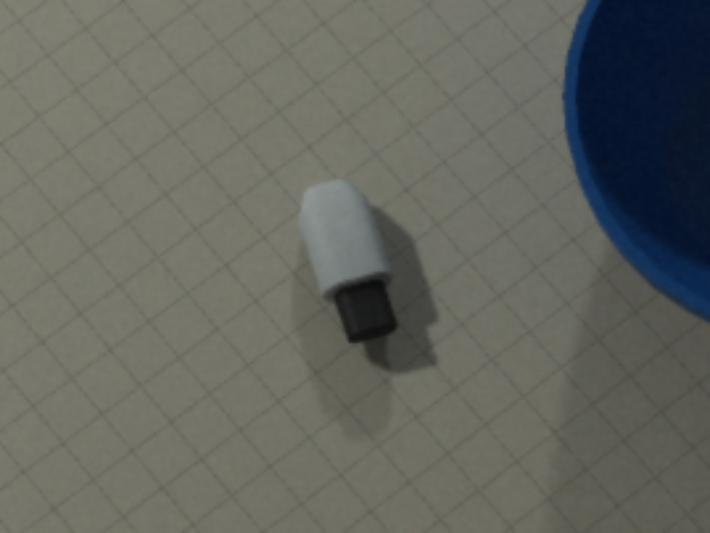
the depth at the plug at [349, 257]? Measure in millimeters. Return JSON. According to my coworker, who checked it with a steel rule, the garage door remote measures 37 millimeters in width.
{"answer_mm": 1152}
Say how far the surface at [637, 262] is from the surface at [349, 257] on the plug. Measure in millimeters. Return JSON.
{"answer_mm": 73}
